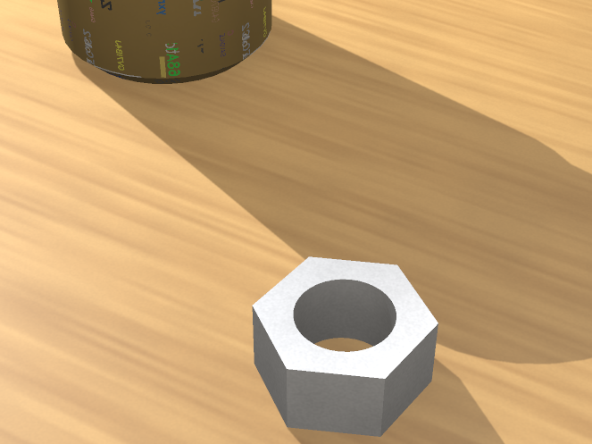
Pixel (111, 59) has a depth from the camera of 374 millimetres.
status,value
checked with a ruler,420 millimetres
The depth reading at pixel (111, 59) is 420 millimetres.
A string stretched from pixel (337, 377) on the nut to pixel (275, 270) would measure 70 millimetres.
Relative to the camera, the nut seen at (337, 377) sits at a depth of 287 millimetres.
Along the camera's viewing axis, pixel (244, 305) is 338 millimetres out.
